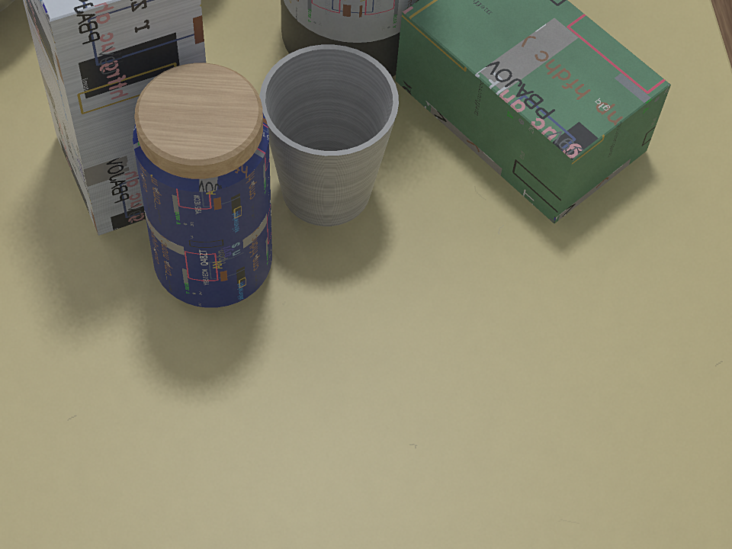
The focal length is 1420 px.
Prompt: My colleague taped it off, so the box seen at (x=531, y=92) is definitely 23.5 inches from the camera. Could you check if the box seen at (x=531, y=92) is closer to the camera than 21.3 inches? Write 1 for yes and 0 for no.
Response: 0

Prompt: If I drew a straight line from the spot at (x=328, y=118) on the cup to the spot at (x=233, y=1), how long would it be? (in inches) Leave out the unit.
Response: 4

